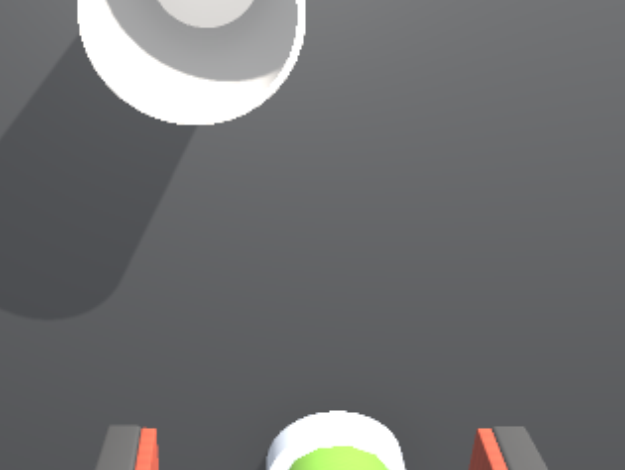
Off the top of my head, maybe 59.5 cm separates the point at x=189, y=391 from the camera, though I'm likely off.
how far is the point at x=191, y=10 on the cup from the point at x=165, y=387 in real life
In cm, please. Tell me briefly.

Around 24 cm.

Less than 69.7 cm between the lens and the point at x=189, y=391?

yes

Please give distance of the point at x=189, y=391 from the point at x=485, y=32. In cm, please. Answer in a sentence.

That's roughly 27.6 cm.

